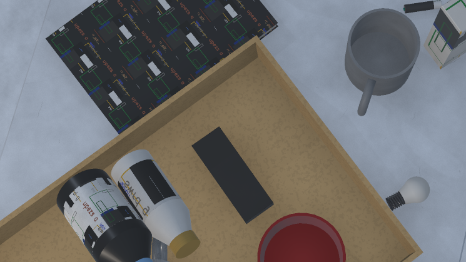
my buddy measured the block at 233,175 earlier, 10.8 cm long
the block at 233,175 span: 10.8 cm
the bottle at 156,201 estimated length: 12.8 cm
